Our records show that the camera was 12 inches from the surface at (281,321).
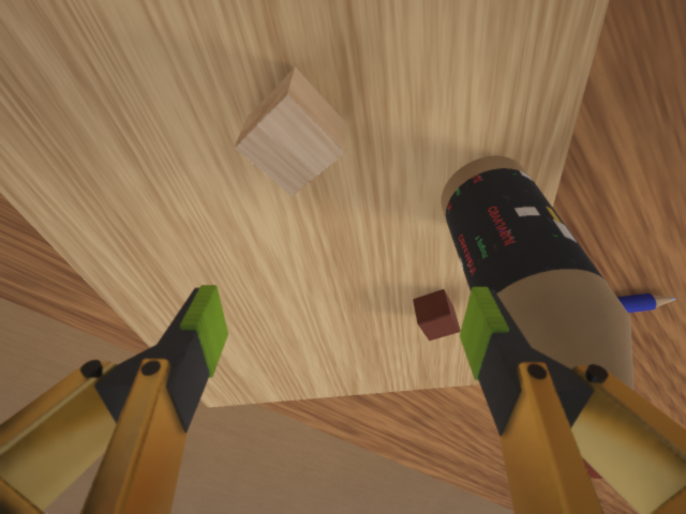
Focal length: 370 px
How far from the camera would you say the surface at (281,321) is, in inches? 12 inches
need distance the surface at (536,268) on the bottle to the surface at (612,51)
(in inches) Roughly 4.4 inches
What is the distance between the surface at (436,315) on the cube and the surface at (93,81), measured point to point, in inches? Roughly 9.5 inches
